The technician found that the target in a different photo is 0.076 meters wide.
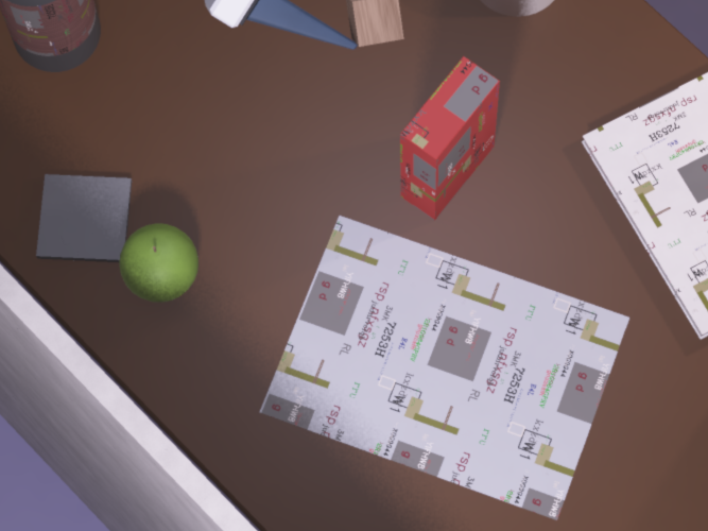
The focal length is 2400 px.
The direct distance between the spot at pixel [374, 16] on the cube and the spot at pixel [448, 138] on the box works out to 0.2 meters.
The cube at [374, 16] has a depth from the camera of 2 meters.
